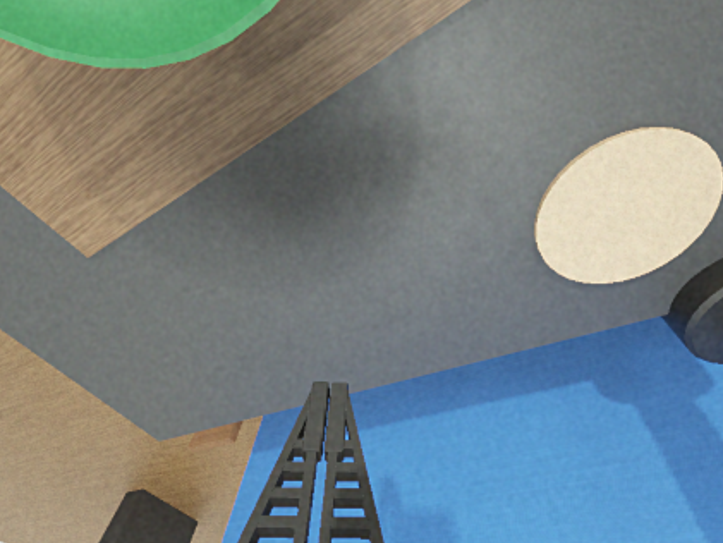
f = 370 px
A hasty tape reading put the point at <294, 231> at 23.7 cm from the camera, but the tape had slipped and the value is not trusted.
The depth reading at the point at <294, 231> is 24.4 cm.
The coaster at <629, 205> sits 21.1 cm from the camera.
